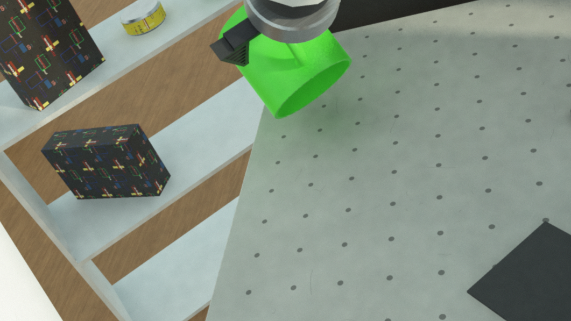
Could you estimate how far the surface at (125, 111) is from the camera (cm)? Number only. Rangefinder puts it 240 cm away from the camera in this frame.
240

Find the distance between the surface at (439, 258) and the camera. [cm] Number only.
51

